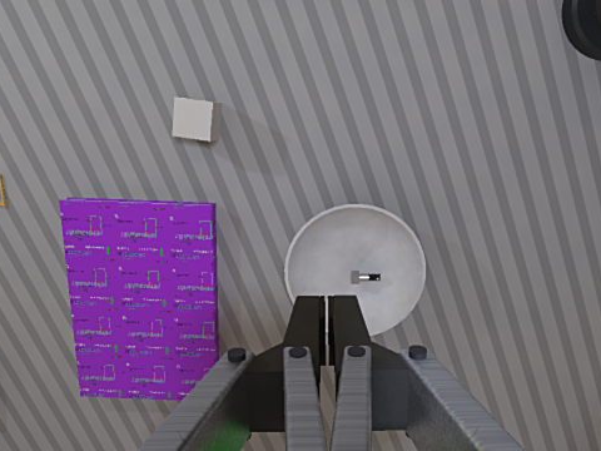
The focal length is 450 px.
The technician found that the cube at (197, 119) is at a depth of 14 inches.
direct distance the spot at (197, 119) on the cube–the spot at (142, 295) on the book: 6.7 inches
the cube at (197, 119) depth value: 14 inches
